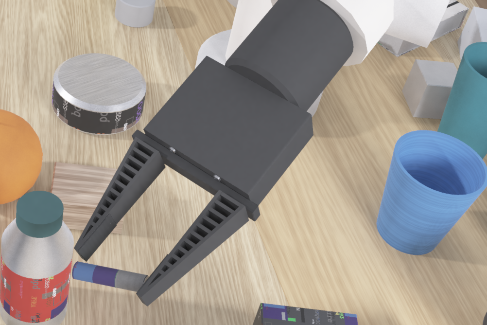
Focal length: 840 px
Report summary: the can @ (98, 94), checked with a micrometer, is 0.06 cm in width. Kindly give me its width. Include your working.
0.06 cm can't be right, so I'll go by the picture.
Distance ≈ 75.9 cm
Edges: (52, 90), (144, 97)
Apparent size = √((144 − 52)² + (97 − 90)²) = 92 px
Real size = distance × apparent size / focal length = 75.9 × 92 / 840 = 8.3 cm
